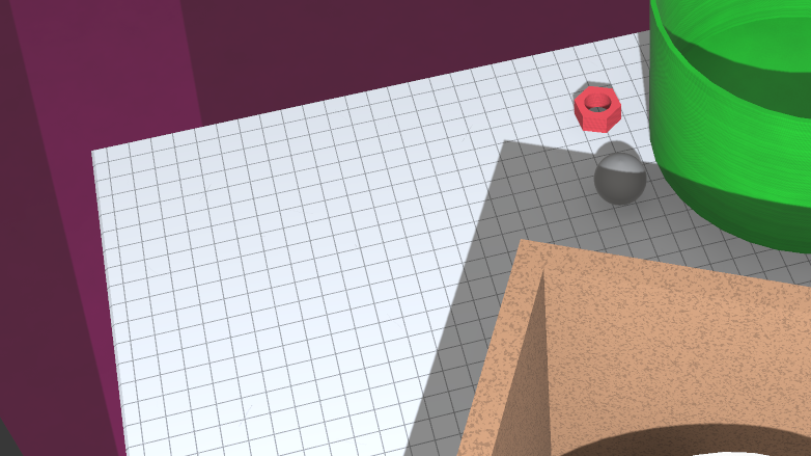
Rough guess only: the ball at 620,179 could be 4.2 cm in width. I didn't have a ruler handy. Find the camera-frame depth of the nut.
94.2 cm
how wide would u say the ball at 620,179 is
3 cm
